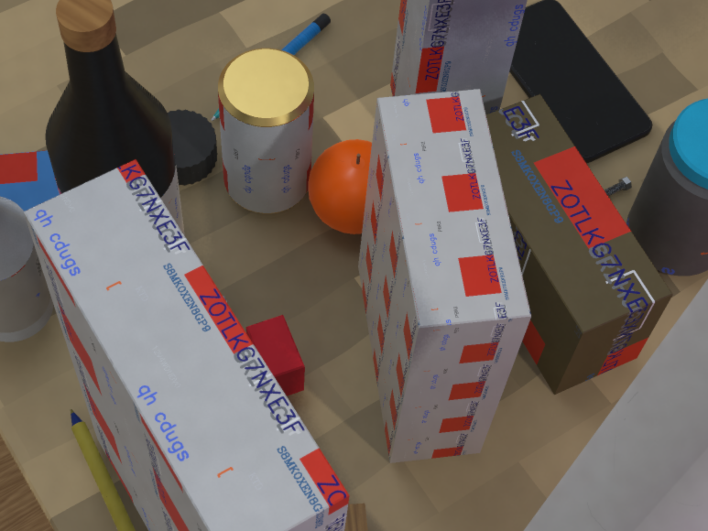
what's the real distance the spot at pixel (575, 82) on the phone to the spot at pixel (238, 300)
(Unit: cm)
32.7 centimeters

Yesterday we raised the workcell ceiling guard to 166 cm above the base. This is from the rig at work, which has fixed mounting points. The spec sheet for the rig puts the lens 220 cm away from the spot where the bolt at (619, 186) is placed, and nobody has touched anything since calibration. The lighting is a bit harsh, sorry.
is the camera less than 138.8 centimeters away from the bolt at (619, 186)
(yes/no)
No

